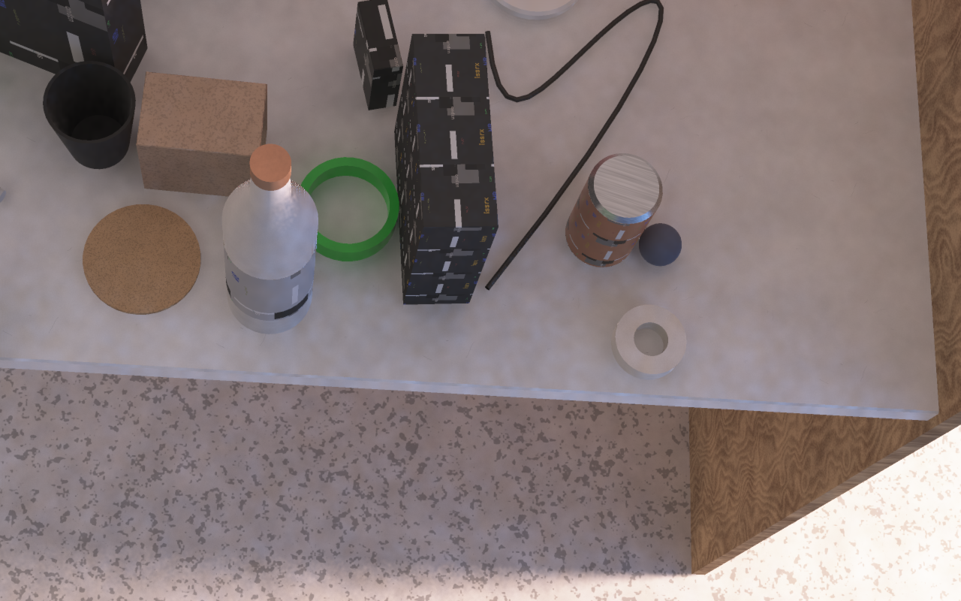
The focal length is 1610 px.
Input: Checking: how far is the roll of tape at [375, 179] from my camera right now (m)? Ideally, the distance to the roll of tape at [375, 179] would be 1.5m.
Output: The roll of tape at [375, 179] has a depth from the camera of 1.48m.
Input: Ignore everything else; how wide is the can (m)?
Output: The can measures 0.06m across.
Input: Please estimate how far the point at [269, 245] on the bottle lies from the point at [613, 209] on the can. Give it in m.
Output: A straight line from the point at [269, 245] on the bottle to the point at [613, 209] on the can would be 0.31m long.
